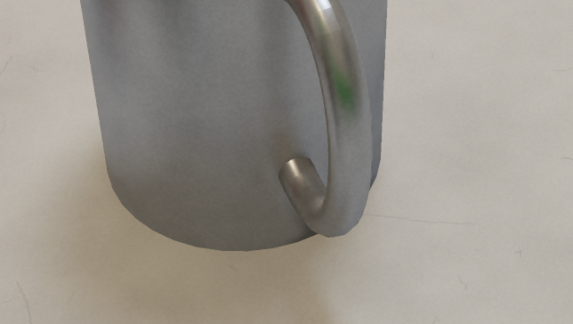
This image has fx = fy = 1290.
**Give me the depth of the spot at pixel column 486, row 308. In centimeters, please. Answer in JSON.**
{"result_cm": 33.3}

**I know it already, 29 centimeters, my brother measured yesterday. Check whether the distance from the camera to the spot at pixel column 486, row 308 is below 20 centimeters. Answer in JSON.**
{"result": false}

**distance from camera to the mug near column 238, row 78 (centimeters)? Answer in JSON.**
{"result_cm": 26.7}

